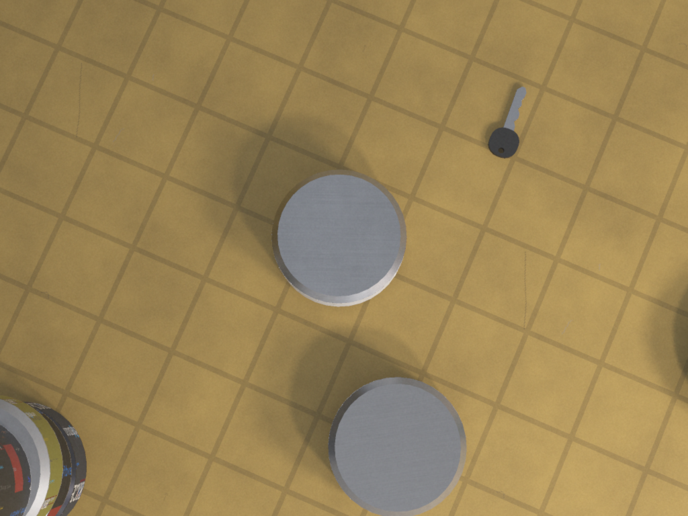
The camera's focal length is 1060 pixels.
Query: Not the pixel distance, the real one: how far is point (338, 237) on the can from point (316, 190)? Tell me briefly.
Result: 3.3 cm
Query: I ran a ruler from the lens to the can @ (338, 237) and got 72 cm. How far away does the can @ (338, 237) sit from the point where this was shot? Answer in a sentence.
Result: It's 72 cm away.
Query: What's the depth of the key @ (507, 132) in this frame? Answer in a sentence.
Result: That's 76.3 cm.
